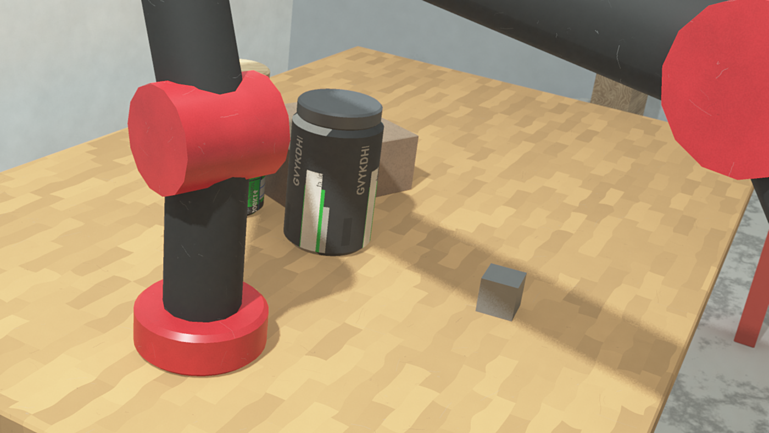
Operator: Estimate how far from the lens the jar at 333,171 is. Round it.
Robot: 33 in
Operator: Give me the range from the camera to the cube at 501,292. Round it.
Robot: 31 in
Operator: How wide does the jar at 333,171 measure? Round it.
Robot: 3 in
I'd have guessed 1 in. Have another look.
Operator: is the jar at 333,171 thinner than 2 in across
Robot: No
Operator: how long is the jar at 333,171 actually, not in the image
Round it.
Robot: 6 in
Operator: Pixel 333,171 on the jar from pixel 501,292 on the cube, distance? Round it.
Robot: 7 in
